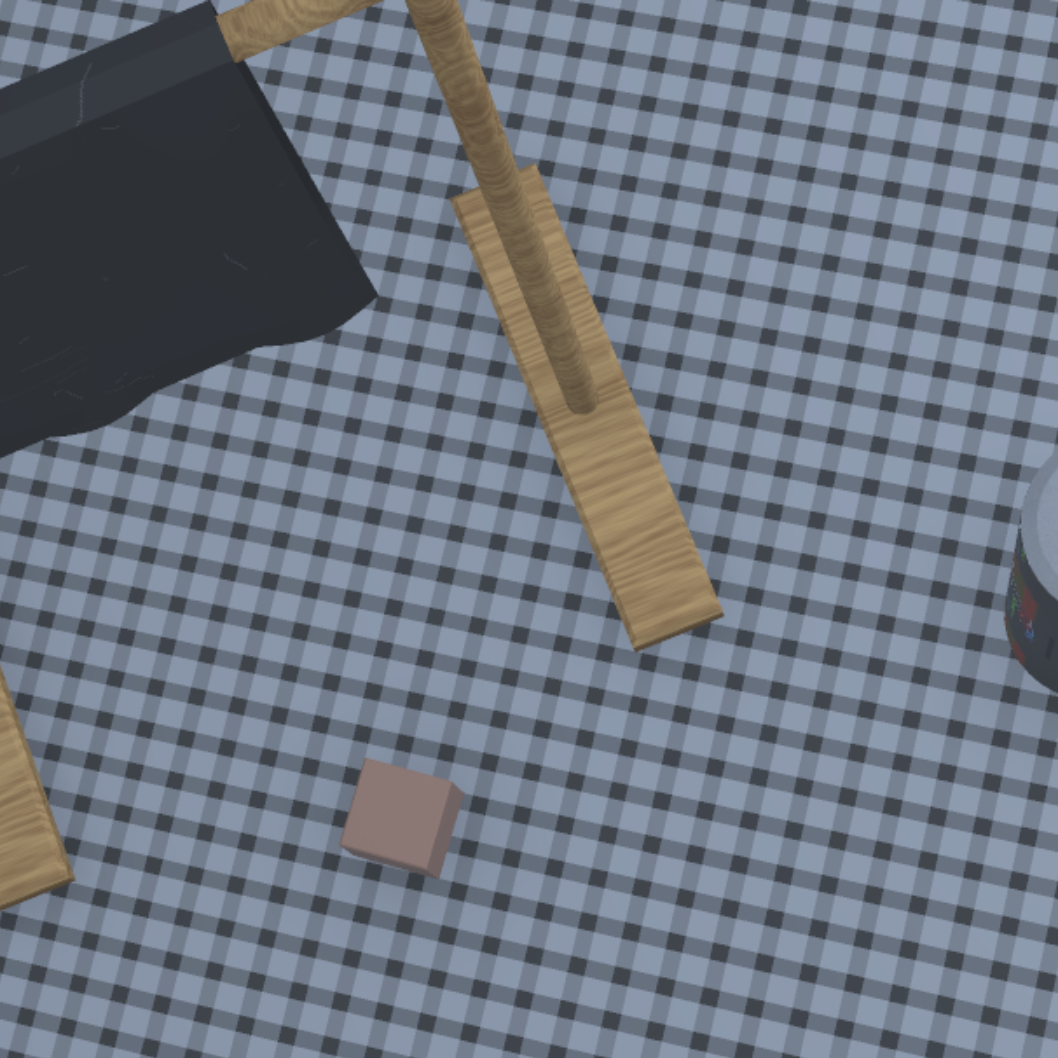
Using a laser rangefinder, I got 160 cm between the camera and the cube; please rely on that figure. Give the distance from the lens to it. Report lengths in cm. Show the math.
Distance from the camera ≈ 160.0 cm (from the question)
There's nothing to calculate: the depth is 160.0 cm.
